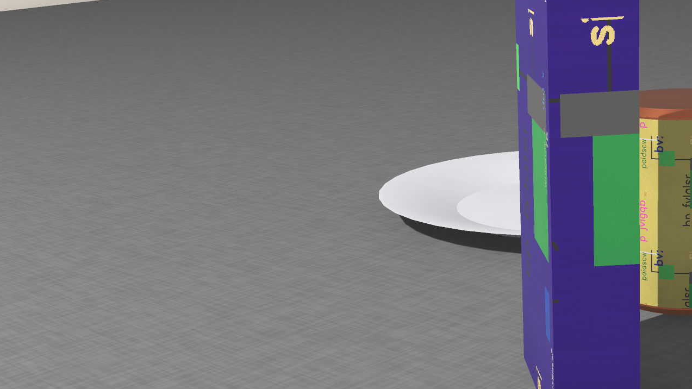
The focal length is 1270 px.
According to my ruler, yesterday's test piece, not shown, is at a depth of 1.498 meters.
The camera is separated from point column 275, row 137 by 1.226 meters.
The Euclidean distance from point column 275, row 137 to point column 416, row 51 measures 0.619 meters.
